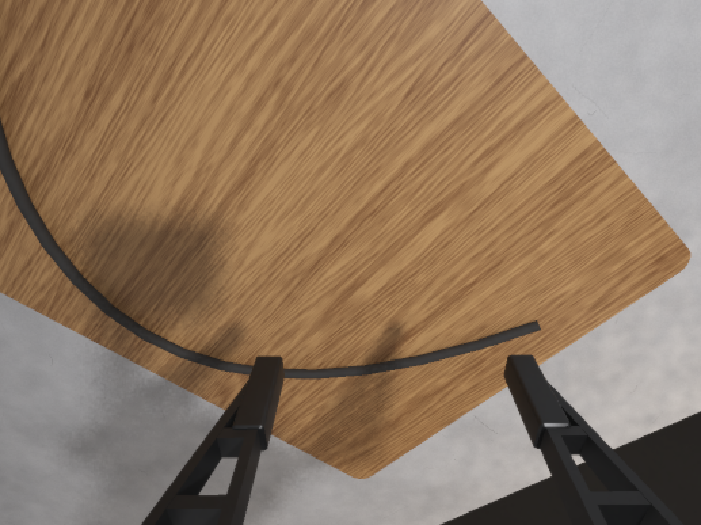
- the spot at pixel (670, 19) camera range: 143 mm
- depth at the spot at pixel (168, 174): 188 mm
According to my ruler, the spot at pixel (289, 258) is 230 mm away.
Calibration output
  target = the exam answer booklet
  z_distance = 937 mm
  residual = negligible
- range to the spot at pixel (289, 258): 230 mm
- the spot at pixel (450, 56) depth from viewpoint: 169 mm
